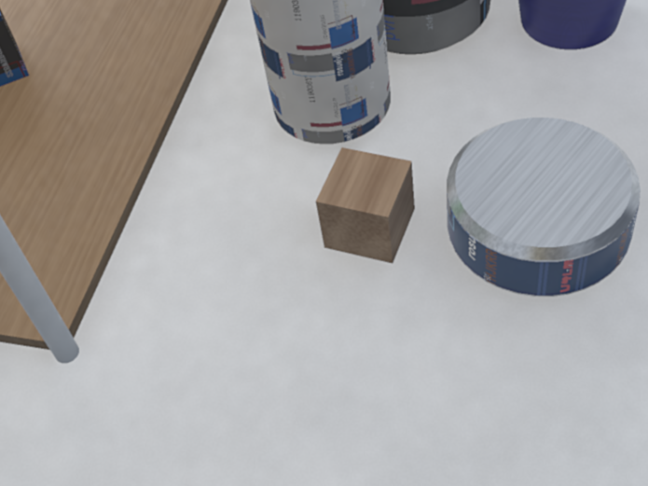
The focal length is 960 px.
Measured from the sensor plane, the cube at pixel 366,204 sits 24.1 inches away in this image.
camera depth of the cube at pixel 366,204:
24.1 inches.
